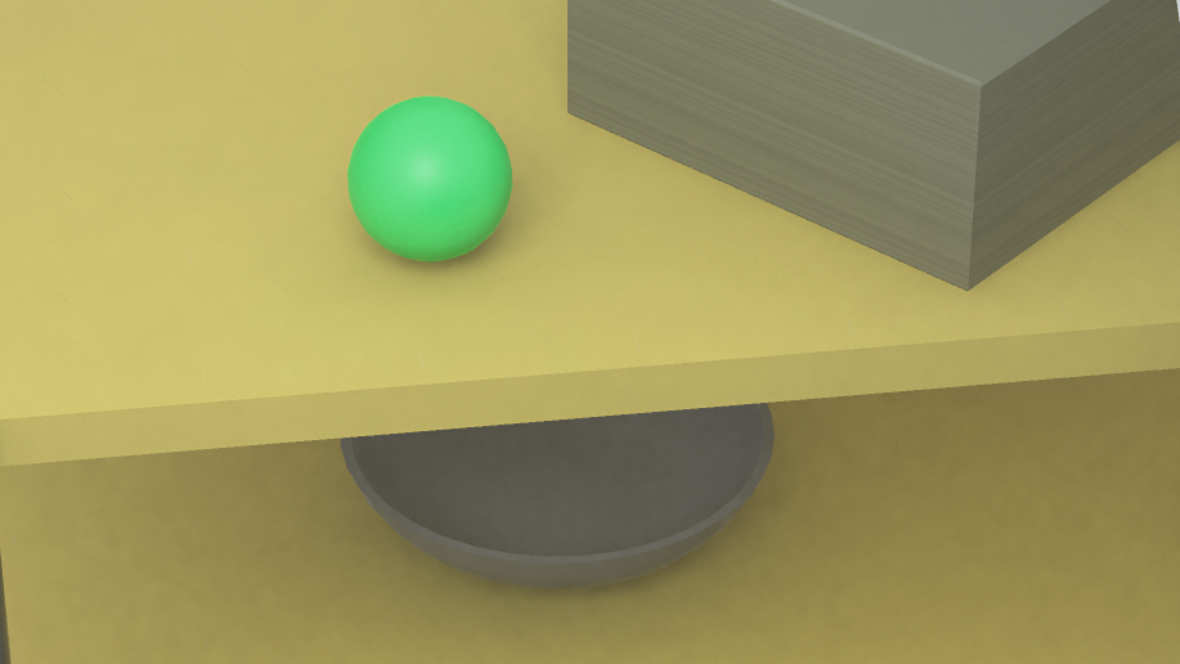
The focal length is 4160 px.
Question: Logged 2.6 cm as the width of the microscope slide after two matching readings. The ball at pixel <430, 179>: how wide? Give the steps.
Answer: Depth ≈ 99.2 cm
Edge pixels: (348, 178), (511, 178)
Span in the image = 511 - 348 = 163 px
Physical span = depth * span in the image / focal length = 99.2 * 163 / 4160 = 3.9 cm
